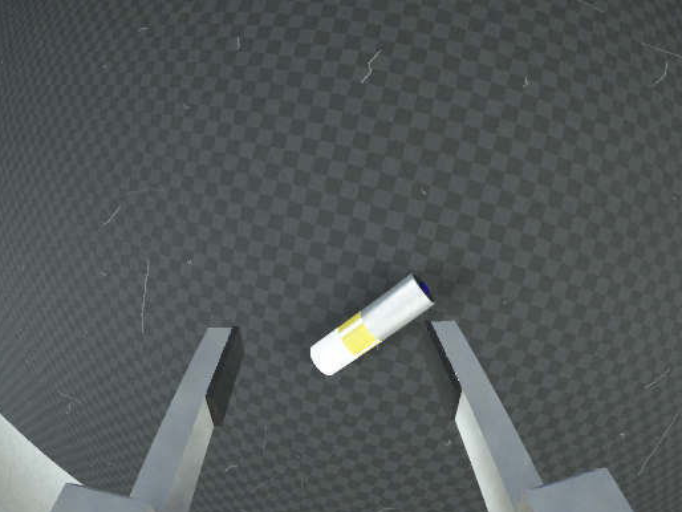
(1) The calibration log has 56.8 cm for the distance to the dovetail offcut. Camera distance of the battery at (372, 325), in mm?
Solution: About 171mm.
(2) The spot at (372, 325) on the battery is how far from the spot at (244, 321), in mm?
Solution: About 77mm.
